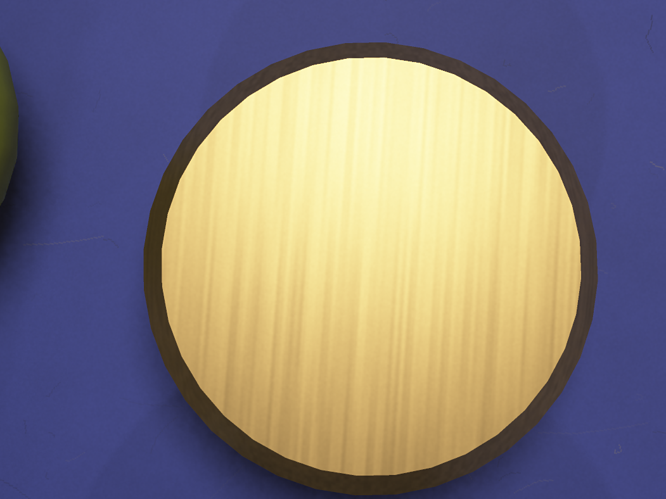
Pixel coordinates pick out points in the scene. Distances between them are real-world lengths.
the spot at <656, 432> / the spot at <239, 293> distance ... 3.8 inches
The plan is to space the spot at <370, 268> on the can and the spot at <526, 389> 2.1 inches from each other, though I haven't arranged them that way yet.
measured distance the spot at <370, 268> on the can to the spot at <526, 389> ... 1.4 inches
